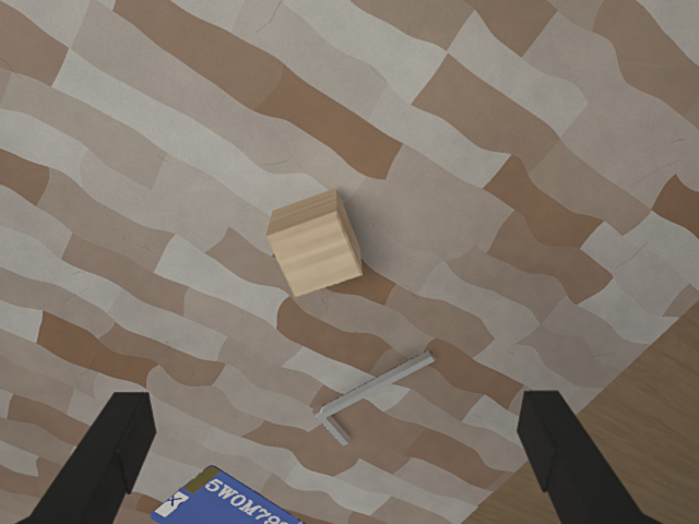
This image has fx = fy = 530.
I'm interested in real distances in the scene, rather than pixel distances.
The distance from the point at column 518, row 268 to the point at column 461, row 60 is 0.088 meters.
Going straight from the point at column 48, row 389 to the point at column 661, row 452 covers 1.58 meters.
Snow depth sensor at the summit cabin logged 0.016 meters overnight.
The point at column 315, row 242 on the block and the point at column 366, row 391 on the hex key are 0.09 meters apart.
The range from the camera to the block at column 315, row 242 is 0.186 meters.
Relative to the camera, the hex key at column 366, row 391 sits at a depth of 0.244 meters.
